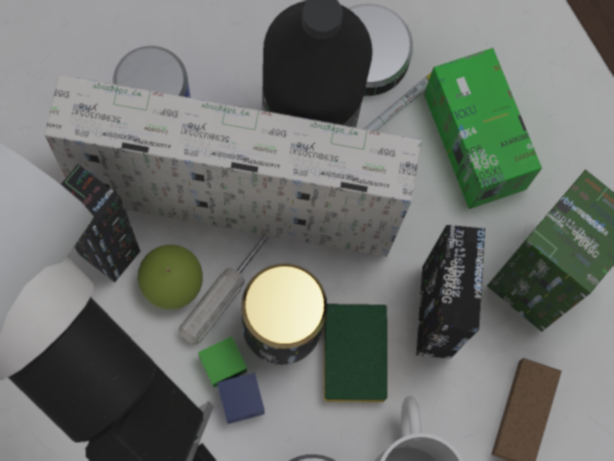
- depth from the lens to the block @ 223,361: 1.24 metres
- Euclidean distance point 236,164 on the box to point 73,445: 0.329 metres
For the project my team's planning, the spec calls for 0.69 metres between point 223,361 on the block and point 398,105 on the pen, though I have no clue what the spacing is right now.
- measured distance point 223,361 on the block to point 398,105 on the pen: 0.302 metres
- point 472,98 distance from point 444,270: 0.206 metres
